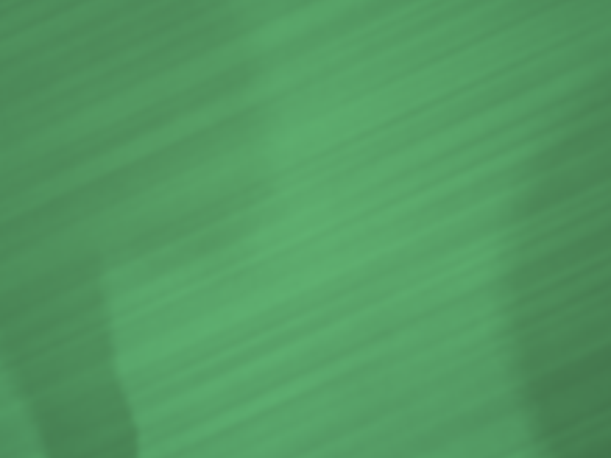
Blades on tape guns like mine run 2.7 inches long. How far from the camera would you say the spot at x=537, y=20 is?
Approximately 4.3 inches
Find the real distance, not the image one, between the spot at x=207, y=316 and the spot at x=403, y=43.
Approximately 1.5 inches
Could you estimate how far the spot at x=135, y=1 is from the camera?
Approximately 4 inches
